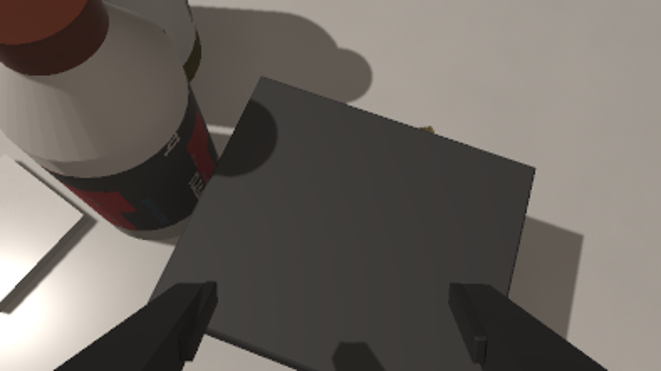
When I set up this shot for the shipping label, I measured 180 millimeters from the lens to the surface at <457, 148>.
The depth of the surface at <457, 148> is 180 millimeters.
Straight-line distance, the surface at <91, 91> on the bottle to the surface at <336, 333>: 97 millimeters.
